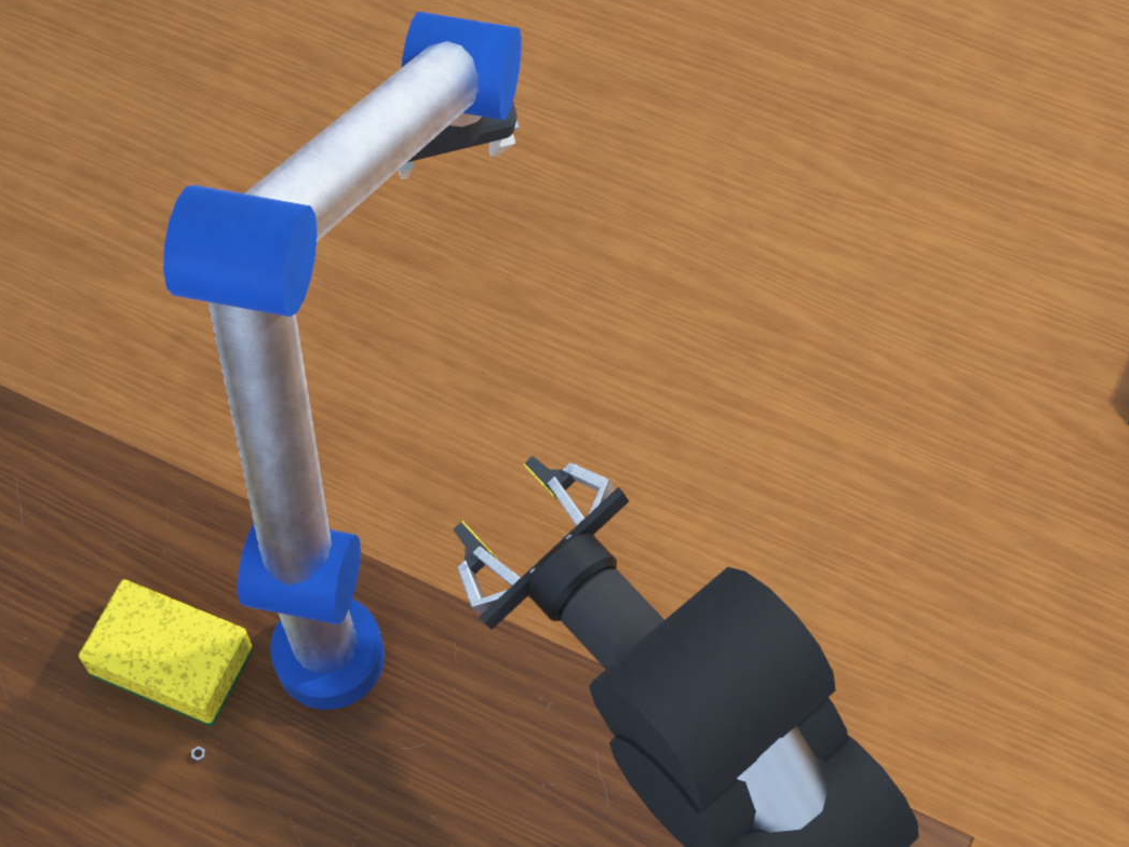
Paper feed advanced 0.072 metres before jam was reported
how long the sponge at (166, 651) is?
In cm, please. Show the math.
Distance from the camera ≈ 163.1 cm
Edges: (97, 622), (235, 681)
Apparent size = √((235 - 97)² + (681 - 622)²) = 150 px
Focal length ≈ 2120 px
Physical size = distance from the camera · apparent size / focal length = 163.1 · 150 / 2120 = 11.5 cm
